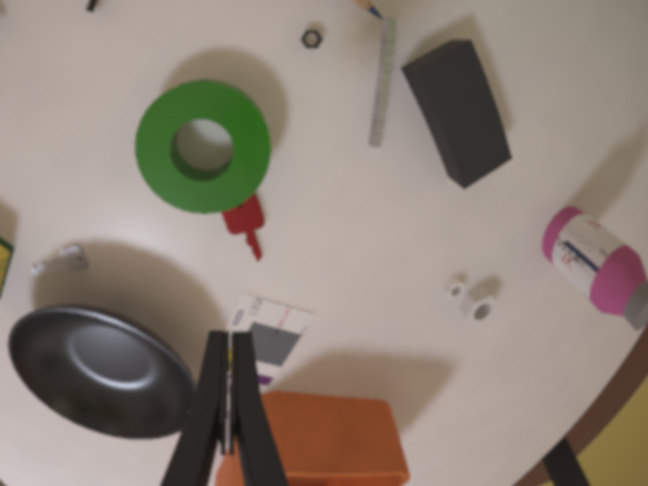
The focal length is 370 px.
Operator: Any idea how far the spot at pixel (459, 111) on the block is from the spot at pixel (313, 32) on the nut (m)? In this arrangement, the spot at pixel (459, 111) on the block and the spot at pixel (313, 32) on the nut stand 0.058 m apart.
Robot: 0.058 m
